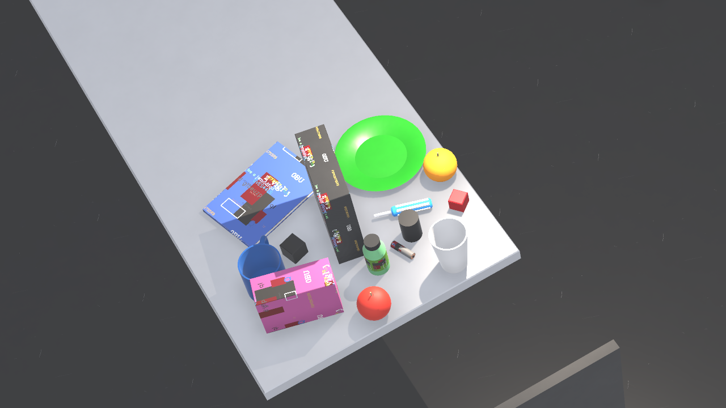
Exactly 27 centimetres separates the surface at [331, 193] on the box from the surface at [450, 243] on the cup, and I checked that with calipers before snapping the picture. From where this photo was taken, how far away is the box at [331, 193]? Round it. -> 335 centimetres
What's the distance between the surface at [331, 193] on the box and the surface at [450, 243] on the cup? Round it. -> 27 centimetres
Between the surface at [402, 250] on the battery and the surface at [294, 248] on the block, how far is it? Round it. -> 21 centimetres
